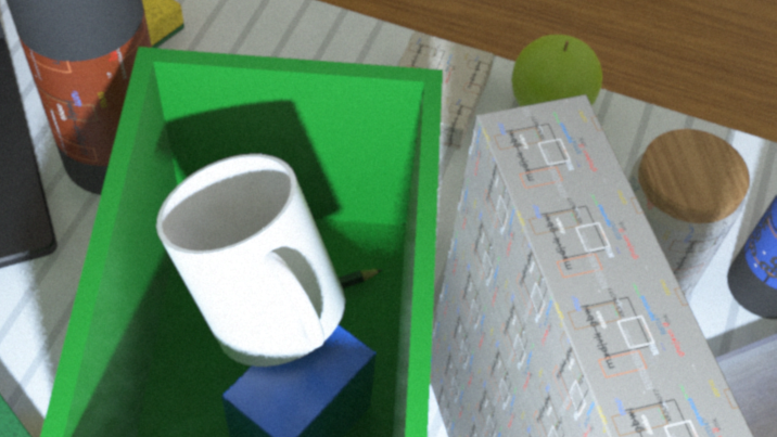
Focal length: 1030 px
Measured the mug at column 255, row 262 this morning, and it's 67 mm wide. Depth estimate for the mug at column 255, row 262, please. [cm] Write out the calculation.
Real size = 6.7 cm (as stated)
Edges: (191, 292), (316, 230)
Size in pixels = √((316 - 191)² + (292 - 230)²) = 140 px
Depth = focal length · real size / size in pixels = 1030 · 6.7 / 140 = 49.3 cm
